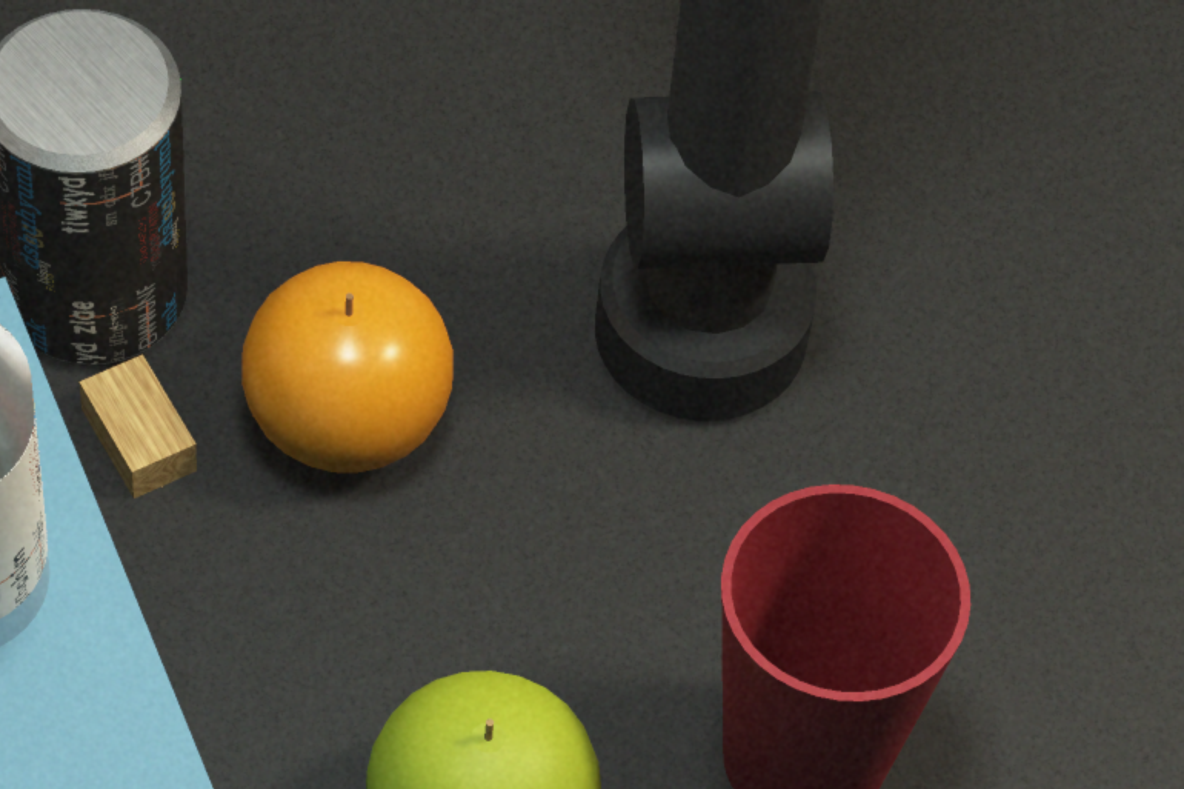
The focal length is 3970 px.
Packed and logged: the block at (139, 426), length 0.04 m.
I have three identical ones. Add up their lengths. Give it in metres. 0.12 m
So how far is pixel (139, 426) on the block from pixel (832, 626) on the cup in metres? Approx. 0.22 m
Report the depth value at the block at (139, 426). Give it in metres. Approx. 1.22 m
